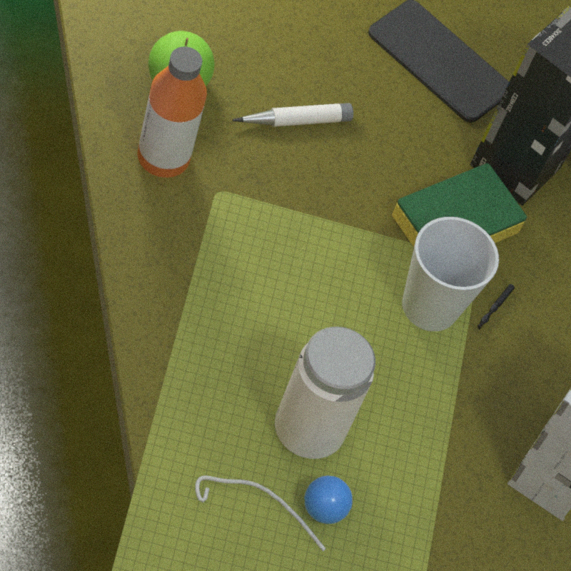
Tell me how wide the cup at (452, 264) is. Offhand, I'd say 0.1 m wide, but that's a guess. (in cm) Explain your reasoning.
Distance ≈ 176.0 cm
Opposite edges: (405, 313), (479, 227)
Apparent span = √((479 - 405)² + (313 - 227)²) = 113 px
Focal length ≈ 1850 px
Actual span = distance × apparent span / focal length = 176.0 × 113 / 1850 = 10.8 cm
